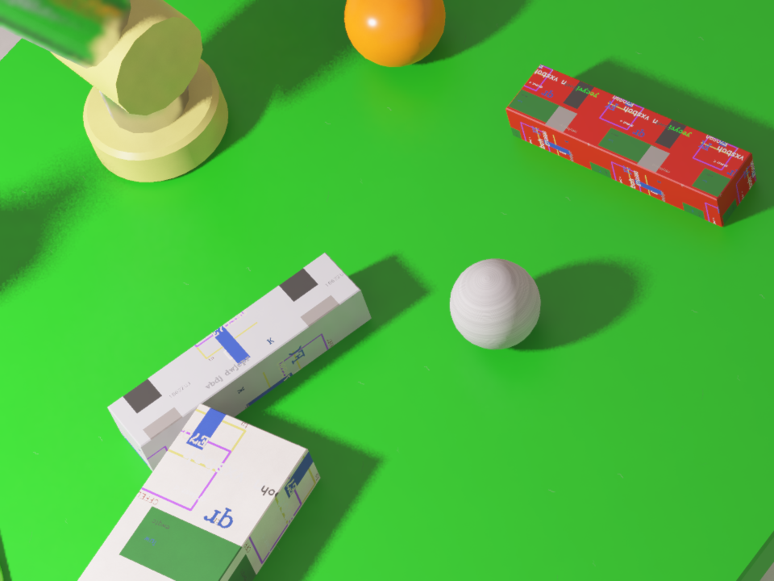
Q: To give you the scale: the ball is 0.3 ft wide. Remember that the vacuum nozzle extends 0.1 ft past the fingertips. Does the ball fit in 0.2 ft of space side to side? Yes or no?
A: No.
